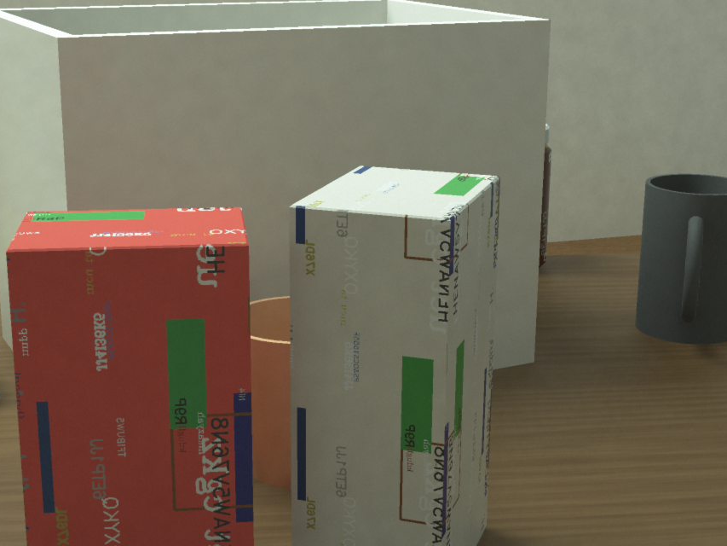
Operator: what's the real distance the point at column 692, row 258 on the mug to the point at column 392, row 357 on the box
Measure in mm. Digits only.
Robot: 373
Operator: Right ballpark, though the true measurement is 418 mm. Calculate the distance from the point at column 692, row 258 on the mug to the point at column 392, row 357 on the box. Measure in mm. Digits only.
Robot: 418
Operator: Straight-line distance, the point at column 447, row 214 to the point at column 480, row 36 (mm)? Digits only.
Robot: 323
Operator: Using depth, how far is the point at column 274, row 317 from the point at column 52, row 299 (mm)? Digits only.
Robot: 237
